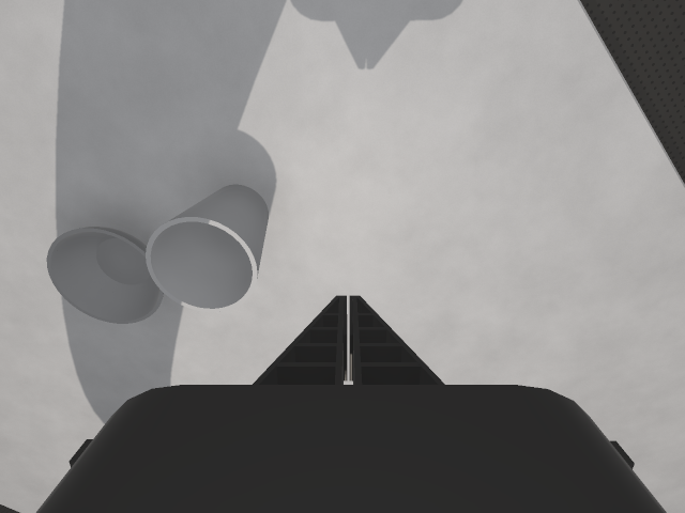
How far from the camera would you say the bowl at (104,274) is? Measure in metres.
0.34 m
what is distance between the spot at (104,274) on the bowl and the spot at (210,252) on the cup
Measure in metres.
0.123 m
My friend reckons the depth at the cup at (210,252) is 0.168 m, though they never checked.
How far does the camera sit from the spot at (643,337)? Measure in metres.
0.366 m
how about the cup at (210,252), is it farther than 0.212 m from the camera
yep
